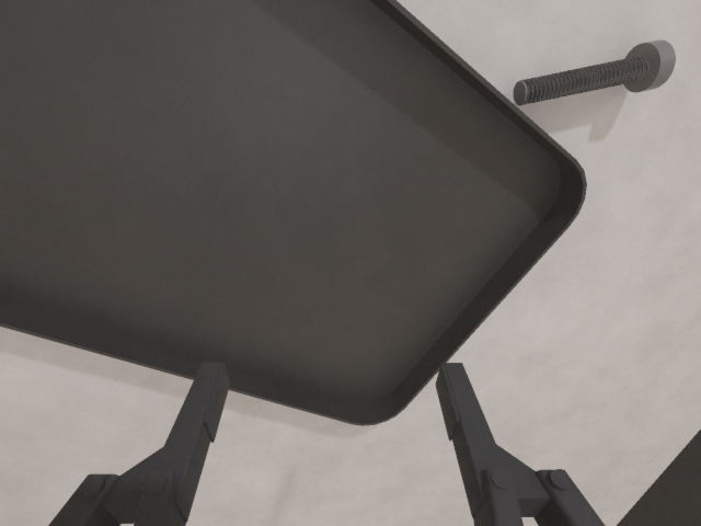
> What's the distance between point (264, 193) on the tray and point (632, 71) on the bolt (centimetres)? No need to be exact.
About 19 cm, straight-line.
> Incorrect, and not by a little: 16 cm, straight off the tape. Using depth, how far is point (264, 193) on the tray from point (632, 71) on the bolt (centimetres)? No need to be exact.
That's given as 16 cm.
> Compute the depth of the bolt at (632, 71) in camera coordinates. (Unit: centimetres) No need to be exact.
15 cm.
